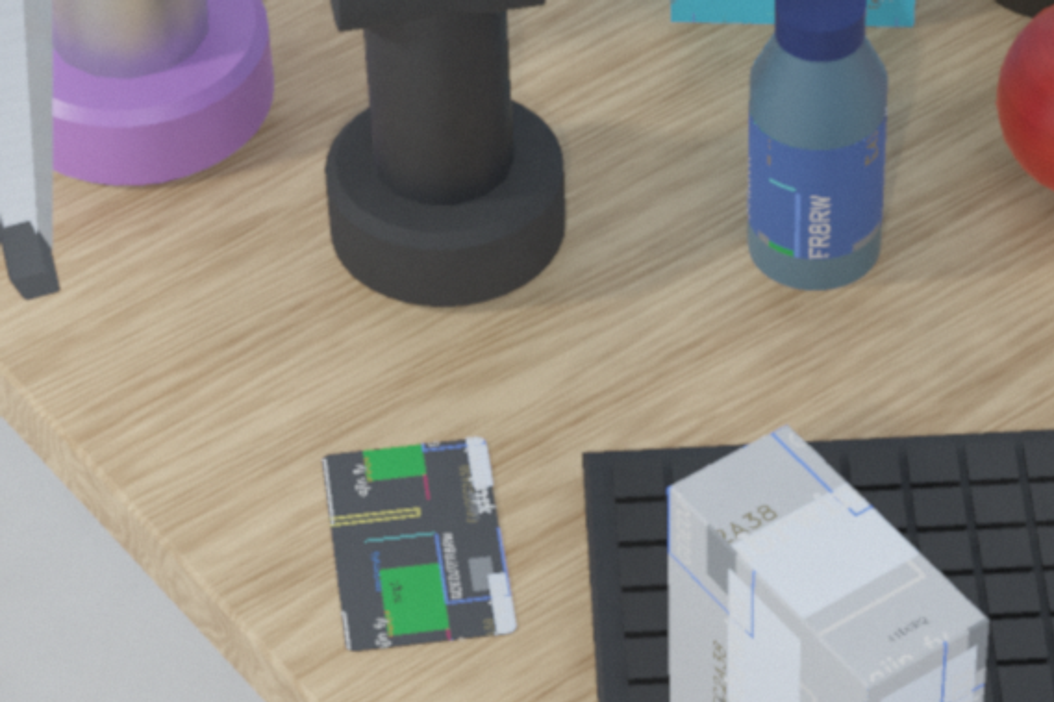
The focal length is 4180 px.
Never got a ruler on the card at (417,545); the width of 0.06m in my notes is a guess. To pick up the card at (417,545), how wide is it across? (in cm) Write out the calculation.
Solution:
Depth ≈ 134.1 cm
Edge pixels: (333, 554), (498, 533)
Size in the image = √((498 - 333)² + (554 - 533)²) = 166 px
Physical size = depth · size in the image / focal length = 134.1 · 166 / 4180 = 5.3 cm
